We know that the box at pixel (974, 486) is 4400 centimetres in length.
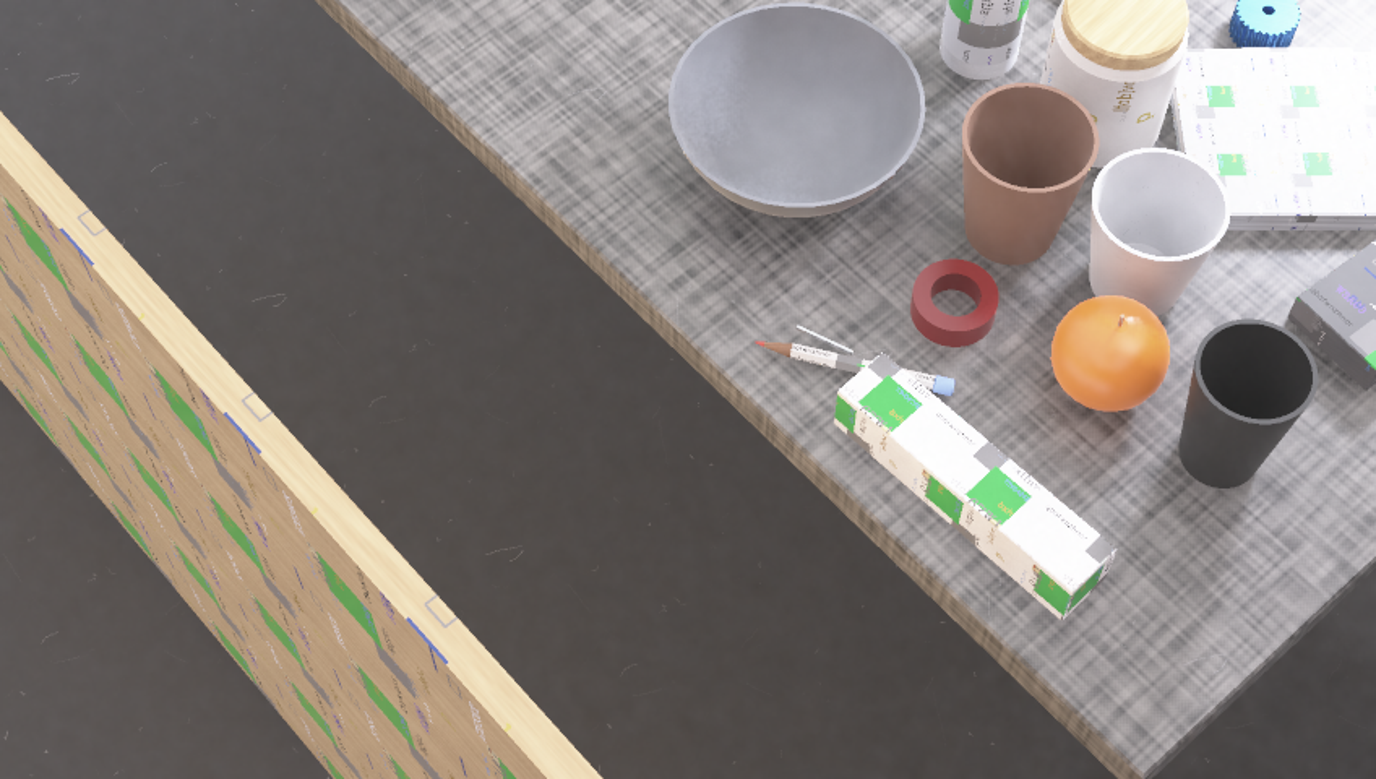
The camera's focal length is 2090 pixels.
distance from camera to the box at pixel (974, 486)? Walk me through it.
4400 centimetres can't be right, so I'll go by the picture.
Physical size ≈ 18.8 cm
Edges: (852, 379), (1093, 588)
Size in pixels = sqrt((1093 - 852)^2 + (588 - 379)^2) = 319 px
Distance from the camera = focal length * physical size / size in pixels = 2090 * 18.8 / 319 = 123.2 cm
